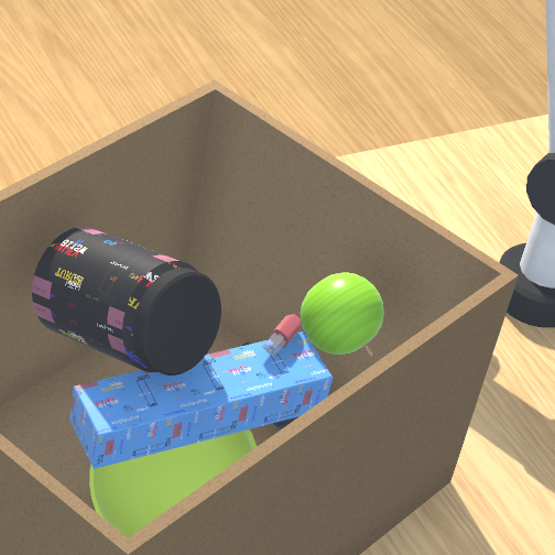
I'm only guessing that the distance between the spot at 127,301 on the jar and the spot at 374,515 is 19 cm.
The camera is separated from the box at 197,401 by 127 cm.
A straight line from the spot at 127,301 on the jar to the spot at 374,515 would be 26 cm long.
